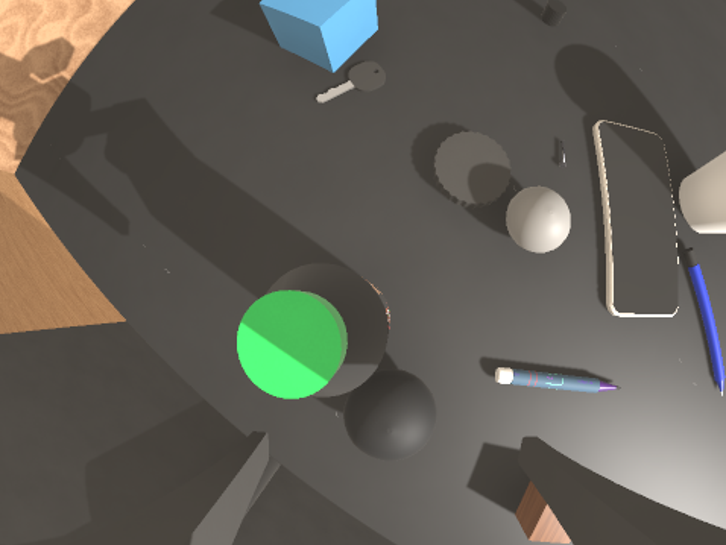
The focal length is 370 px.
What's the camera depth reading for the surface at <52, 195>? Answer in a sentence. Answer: It's 27.8 centimetres away.
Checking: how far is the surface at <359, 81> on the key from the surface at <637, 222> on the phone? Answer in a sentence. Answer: They're about 23.3 centimetres apart.
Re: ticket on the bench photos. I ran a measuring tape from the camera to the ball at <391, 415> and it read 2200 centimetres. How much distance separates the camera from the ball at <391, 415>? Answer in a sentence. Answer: It looks closer to 18.3 centimetres, so I'd double-check that 2200 centimetres.
